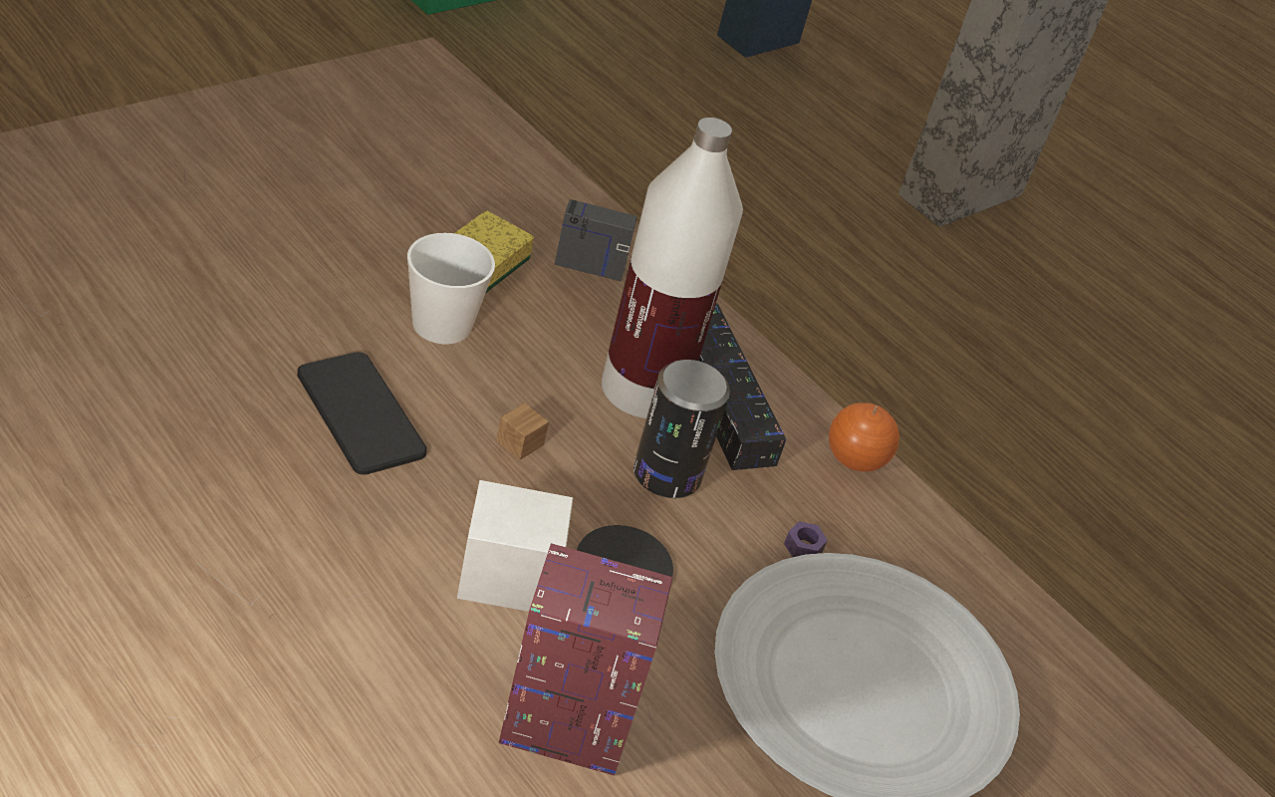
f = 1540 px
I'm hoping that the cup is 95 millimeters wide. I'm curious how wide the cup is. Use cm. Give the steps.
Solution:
Depth ≈ 148.0 cm
Endpoints: (410, 288), (486, 288)
Span in pixels = 486 - 410 = 76 px
Real span = depth · span in pixels / focal length = 148.0 · 76 / 1540 = 7.3 cm
